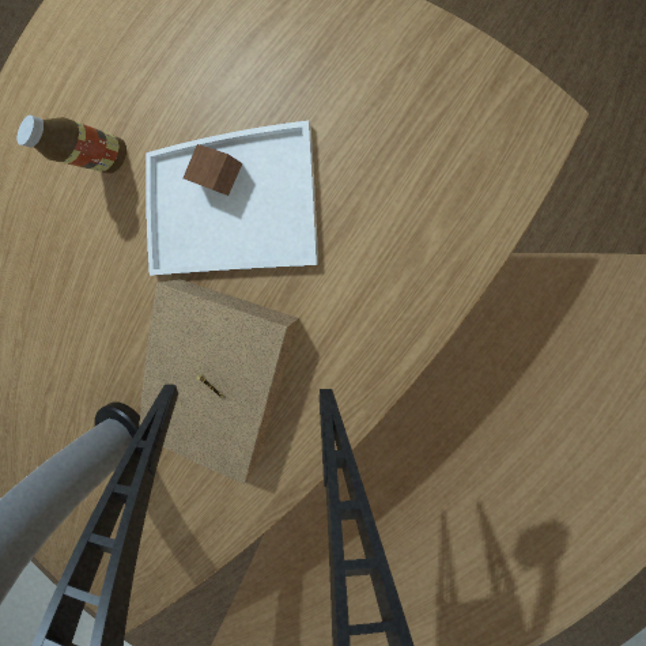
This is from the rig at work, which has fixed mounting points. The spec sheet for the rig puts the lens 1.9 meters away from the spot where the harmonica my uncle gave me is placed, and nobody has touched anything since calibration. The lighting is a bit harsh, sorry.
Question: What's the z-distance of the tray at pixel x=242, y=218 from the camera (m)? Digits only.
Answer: 0.313

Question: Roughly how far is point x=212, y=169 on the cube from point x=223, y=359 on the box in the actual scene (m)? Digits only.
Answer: 0.172

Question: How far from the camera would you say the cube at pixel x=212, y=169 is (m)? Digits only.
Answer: 0.273

